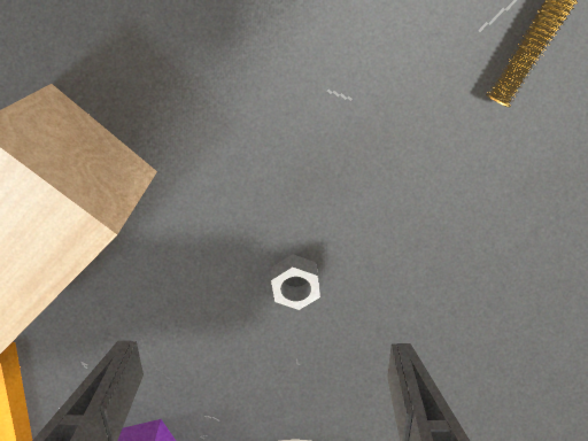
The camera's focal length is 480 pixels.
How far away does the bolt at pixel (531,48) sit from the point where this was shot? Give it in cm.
12.6 cm
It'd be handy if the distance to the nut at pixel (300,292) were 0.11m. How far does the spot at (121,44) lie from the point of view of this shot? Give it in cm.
13.5 cm
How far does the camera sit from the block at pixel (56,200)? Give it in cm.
11.4 cm
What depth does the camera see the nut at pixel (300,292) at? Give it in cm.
17.3 cm
